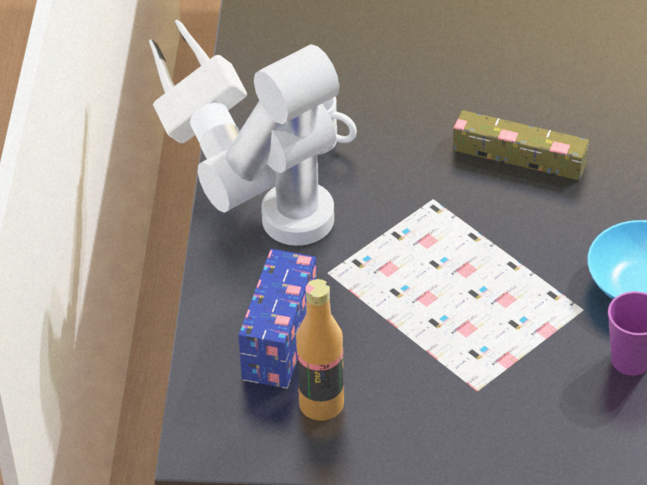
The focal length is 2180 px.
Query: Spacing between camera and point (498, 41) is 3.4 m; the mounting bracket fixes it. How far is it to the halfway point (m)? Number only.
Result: 1.7
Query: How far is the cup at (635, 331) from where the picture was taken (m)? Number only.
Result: 2.95
